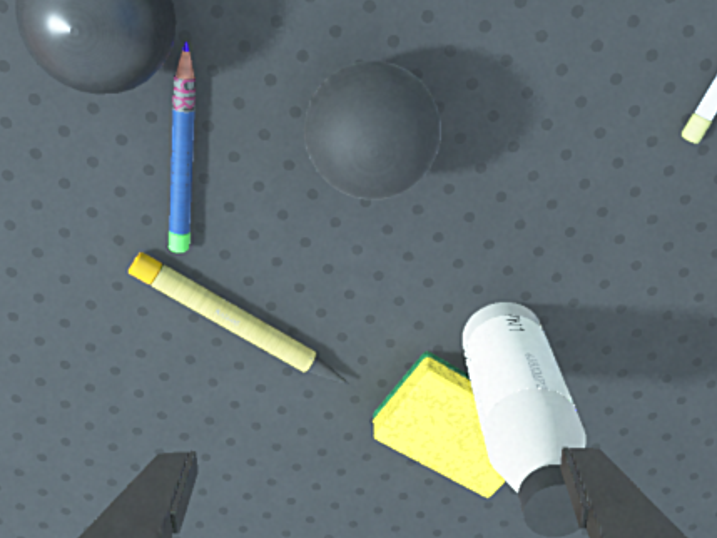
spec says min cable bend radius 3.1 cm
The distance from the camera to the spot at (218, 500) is 52 cm.
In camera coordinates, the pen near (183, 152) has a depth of 40 cm.
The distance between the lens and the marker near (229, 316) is 45 cm.
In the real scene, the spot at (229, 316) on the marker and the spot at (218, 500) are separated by 15 cm, point to point.
